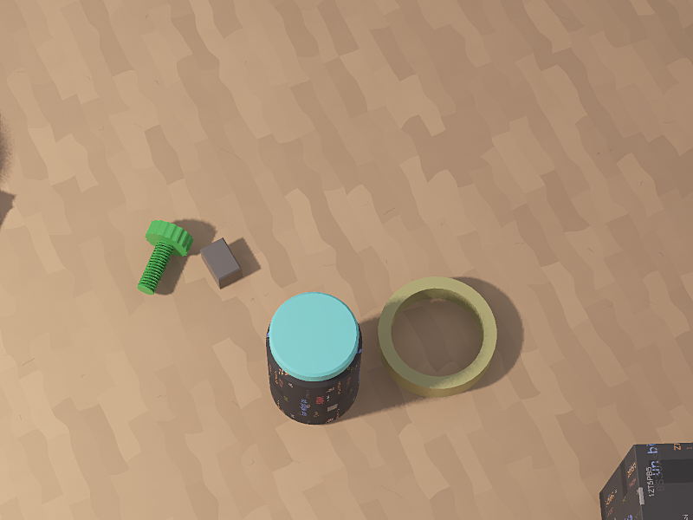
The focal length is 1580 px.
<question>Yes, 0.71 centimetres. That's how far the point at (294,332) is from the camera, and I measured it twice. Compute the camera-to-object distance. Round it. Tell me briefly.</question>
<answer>0.71 centimetres can't be right. It looks like about 118 centimetres.</answer>
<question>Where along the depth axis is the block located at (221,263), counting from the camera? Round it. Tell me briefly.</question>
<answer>131 centimetres from the camera.</answer>
